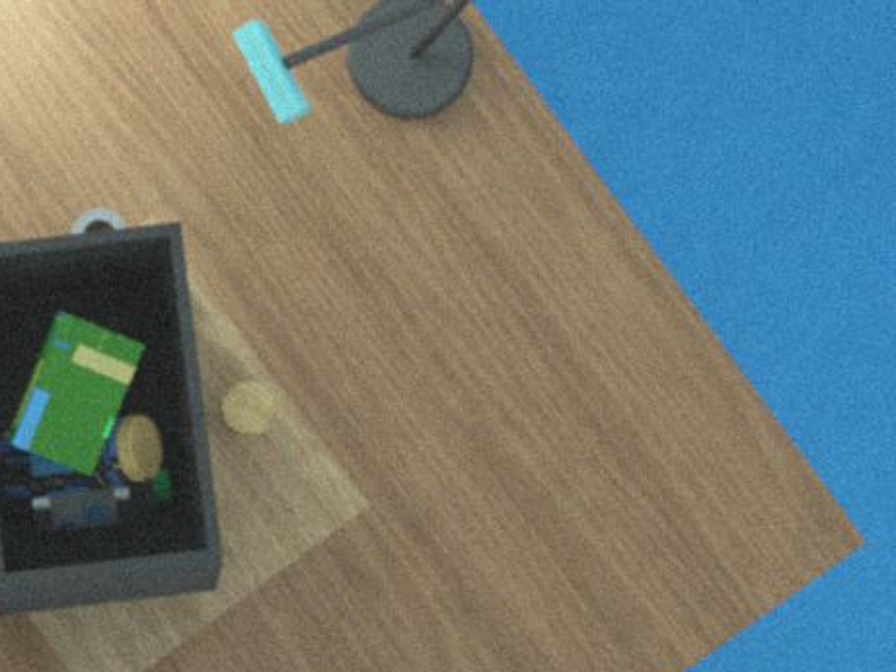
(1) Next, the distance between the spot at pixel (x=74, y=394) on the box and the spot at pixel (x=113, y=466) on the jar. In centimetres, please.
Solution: approximately 9 centimeters
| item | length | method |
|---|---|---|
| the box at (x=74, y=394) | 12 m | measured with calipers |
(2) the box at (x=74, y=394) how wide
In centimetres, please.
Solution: approximately 8 centimeters
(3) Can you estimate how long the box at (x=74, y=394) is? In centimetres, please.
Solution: That 12 m doesn't fit this picture. I'd estimate 12 centimeters.
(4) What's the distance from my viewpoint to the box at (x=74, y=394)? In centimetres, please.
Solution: approximately 402 centimeters
